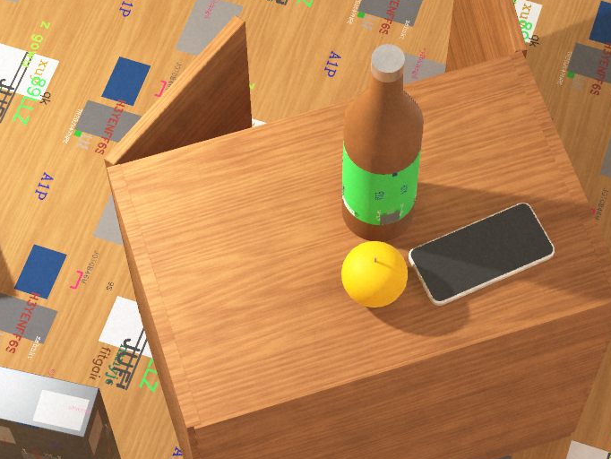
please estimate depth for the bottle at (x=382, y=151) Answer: 1.67 m.
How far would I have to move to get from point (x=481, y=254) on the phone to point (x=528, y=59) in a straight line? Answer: 0.66 m.
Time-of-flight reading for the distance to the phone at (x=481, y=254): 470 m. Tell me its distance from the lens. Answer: 470 m can't be right. It looks like about 1.82 m.
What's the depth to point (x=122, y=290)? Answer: 2.28 m.
